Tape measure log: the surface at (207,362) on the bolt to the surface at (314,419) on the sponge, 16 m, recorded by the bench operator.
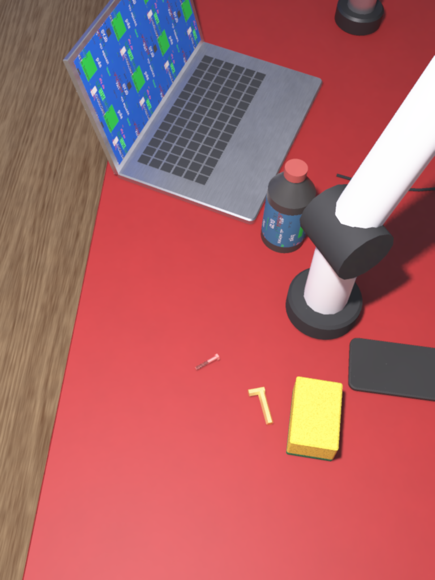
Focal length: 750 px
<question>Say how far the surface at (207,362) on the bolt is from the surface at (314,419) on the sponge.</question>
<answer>It looks closer to 16 cm, so I'd double-check that 16 m.</answer>
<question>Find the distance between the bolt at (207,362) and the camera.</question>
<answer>97 cm</answer>
